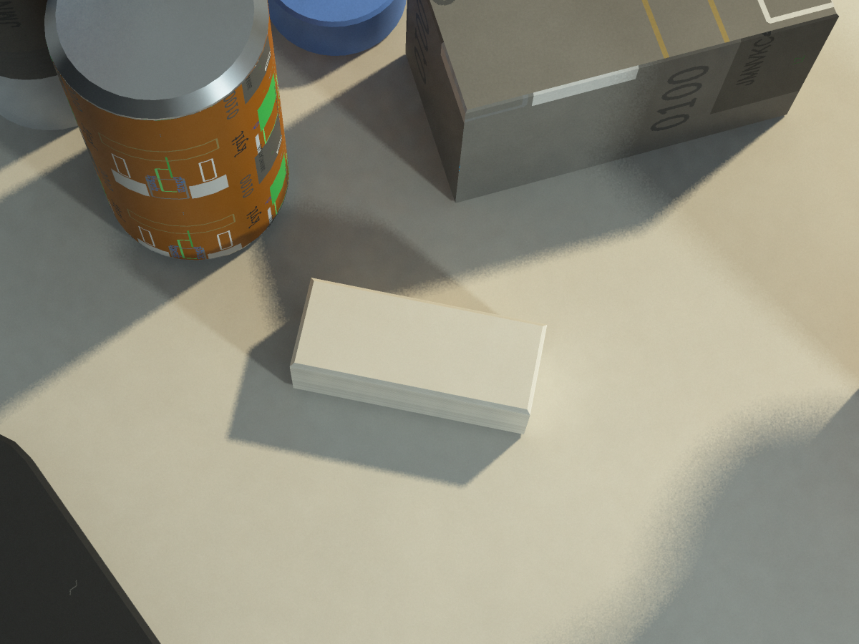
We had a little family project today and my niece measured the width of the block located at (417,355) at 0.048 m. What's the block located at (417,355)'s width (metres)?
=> 0.048 m
